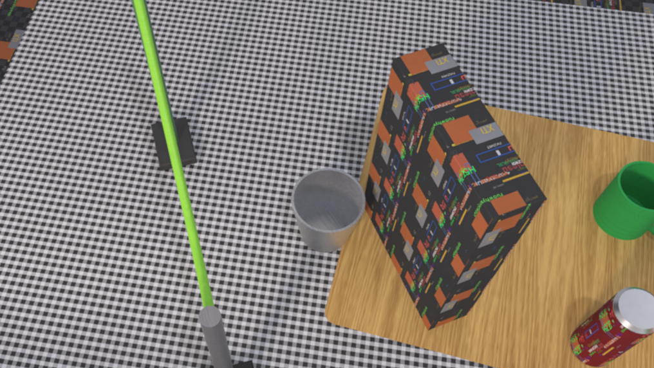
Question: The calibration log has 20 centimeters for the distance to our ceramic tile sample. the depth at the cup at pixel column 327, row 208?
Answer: 93 centimeters

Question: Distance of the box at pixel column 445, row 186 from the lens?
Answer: 67.3 centimeters

